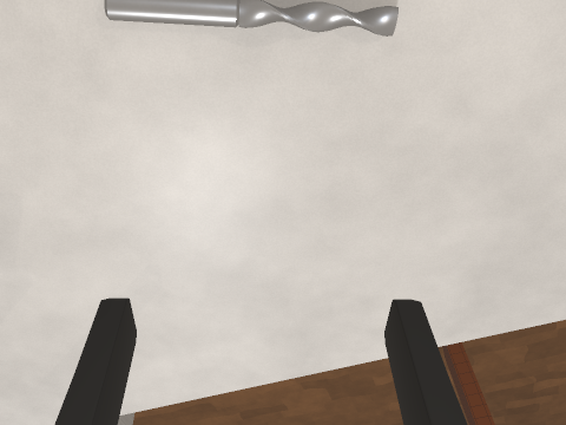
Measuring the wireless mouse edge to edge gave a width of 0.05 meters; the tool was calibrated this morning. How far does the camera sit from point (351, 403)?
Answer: 2.152 meters
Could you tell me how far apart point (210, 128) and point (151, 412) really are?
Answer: 2.16 meters
